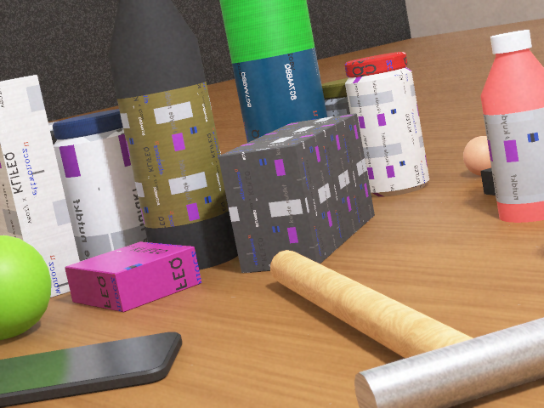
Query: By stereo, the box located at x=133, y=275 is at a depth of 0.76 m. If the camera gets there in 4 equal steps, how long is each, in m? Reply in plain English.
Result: Going by the figure you gave, it's 0.19 m.
